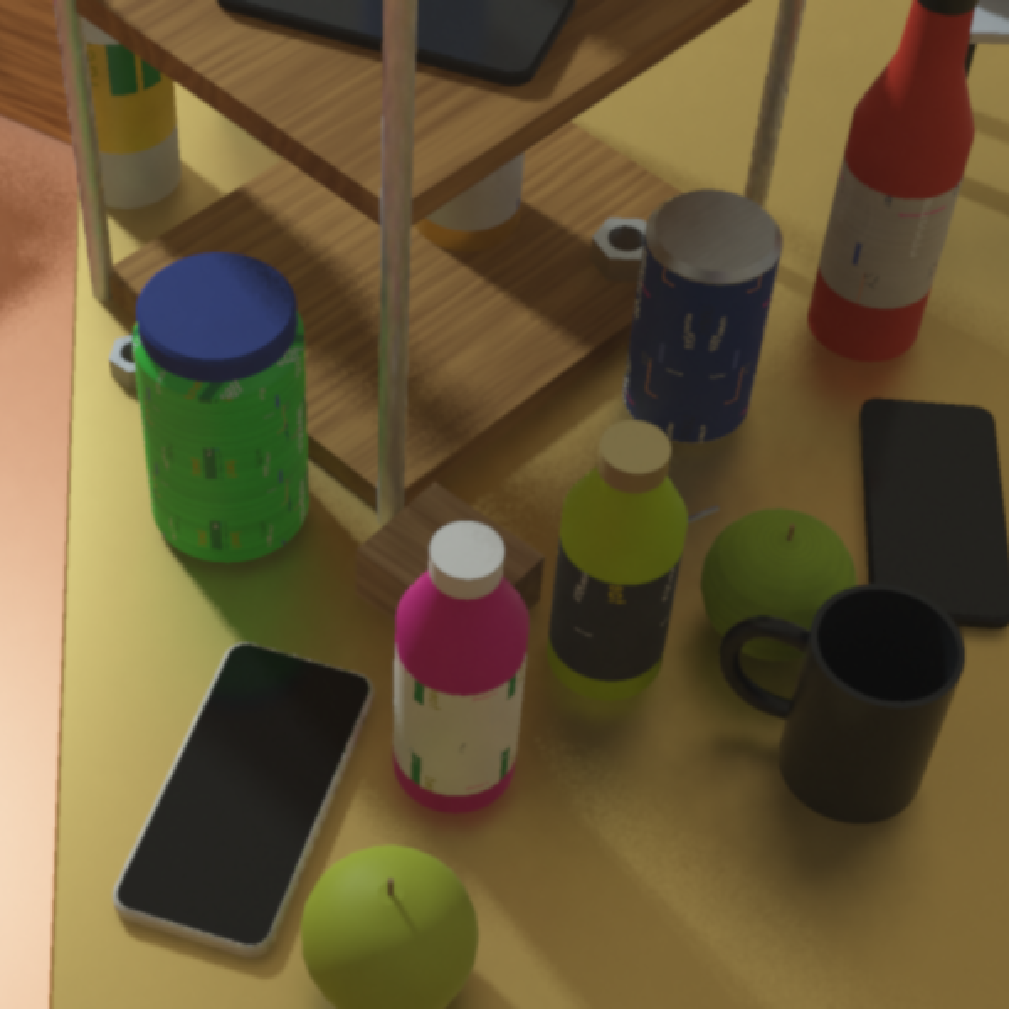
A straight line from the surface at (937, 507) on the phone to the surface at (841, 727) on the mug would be 200 mm long.
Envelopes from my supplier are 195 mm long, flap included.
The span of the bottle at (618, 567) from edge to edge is 54 mm.
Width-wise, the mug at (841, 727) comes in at 94 mm.
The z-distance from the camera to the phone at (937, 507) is 1056 mm.
